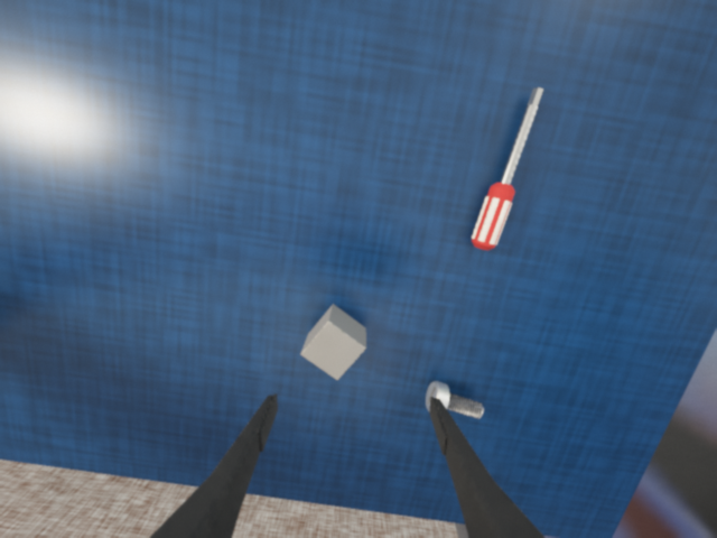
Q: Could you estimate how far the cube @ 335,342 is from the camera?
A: Approximately 20.1 centimetres
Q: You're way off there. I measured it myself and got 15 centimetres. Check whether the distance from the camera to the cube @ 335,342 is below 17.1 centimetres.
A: Yes
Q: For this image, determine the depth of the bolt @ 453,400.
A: Approximately 17.2 centimetres
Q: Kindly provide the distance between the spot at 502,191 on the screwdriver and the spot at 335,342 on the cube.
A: Approximately 10.7 centimetres
